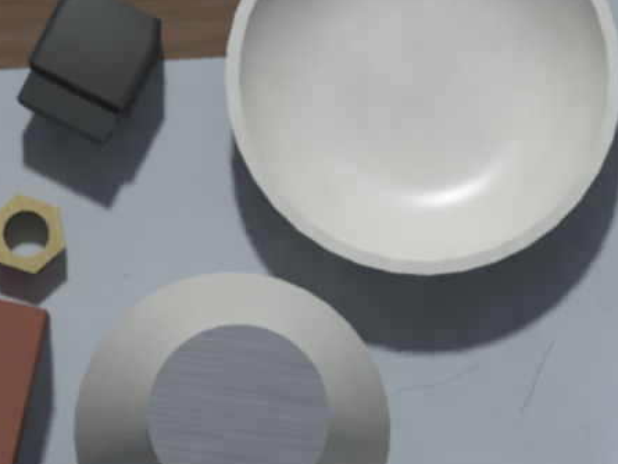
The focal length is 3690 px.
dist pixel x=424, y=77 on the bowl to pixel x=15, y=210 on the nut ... 0.097 m
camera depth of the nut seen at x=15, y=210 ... 0.829 m
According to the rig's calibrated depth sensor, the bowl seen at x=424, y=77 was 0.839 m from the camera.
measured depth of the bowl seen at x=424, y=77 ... 0.839 m
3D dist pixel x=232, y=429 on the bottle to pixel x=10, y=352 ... 0.212 m
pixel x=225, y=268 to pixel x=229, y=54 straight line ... 0.051 m
